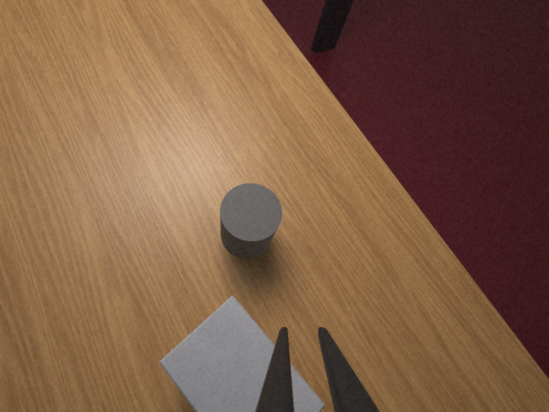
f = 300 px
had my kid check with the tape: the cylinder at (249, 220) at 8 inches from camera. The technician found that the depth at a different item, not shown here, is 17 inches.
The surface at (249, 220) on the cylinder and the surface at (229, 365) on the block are 3 inches apart.
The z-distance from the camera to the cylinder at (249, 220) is 8 inches.
